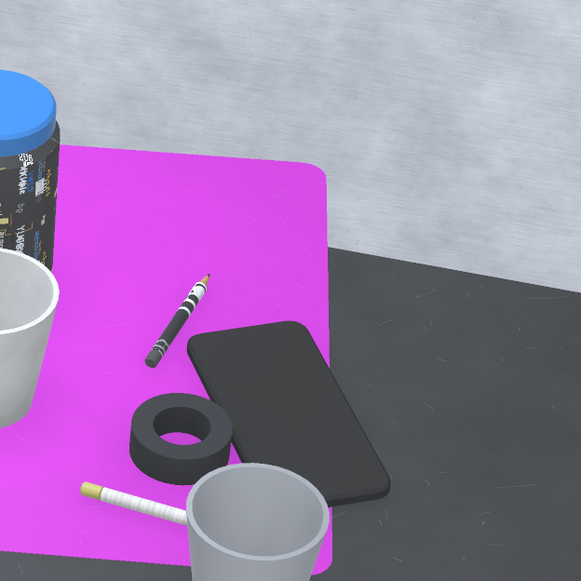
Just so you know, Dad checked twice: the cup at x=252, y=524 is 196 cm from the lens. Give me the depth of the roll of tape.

Approximately 211 cm

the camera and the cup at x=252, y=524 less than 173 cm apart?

No

